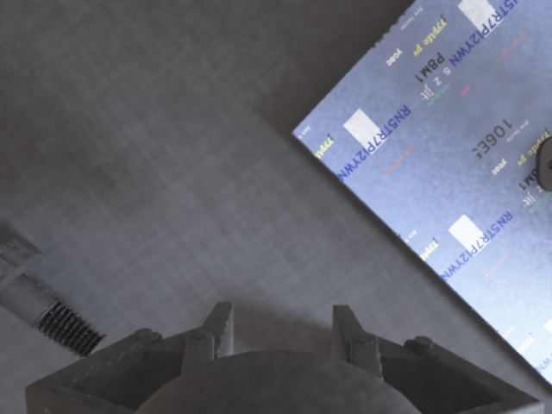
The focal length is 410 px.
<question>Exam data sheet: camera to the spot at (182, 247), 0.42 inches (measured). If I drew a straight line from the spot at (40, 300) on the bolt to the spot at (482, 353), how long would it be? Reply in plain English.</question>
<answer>About 8.3 inches.</answer>
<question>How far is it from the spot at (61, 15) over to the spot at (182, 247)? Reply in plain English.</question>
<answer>Looks like 4.6 inches.</answer>
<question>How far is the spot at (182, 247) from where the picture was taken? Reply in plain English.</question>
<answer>About 7.7 inches, going by the photo. Is 0.42 inches a typo?</answer>
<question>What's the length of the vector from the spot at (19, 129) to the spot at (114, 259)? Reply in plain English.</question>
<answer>I'd say 2.9 inches.</answer>
